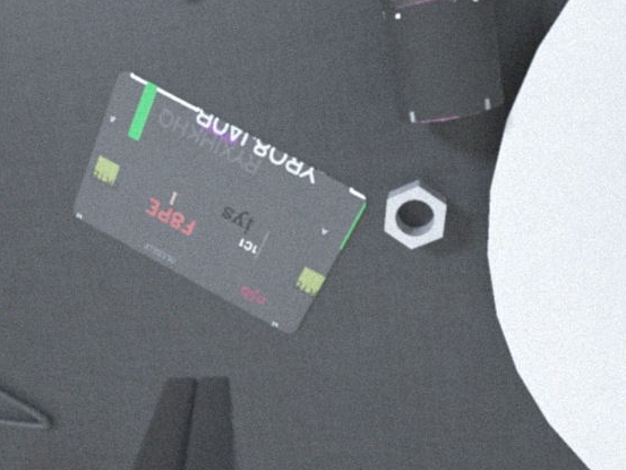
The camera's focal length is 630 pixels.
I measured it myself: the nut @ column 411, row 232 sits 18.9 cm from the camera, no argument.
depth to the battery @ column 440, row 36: 15.1 cm
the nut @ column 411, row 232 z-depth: 18.9 cm
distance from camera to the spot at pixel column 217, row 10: 18.4 cm
